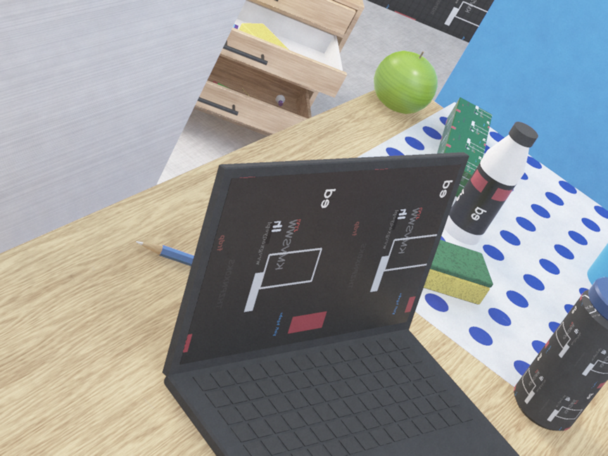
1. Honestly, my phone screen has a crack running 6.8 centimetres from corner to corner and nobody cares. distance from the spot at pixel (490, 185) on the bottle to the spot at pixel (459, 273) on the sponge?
About 13.4 centimetres, straight-line.
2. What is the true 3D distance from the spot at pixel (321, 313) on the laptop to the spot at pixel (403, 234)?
Somewhere around 10.8 centimetres.
